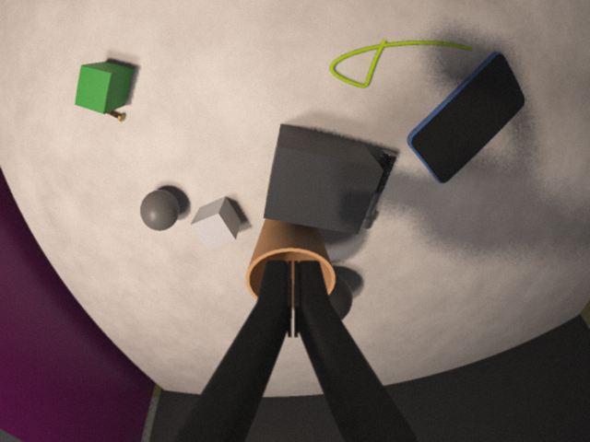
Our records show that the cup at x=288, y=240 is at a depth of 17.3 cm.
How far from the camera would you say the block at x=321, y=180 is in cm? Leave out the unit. 16.2
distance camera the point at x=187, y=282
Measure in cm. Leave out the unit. 29.4
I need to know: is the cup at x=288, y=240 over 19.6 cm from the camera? no
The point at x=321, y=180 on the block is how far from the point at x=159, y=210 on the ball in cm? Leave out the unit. 13.4
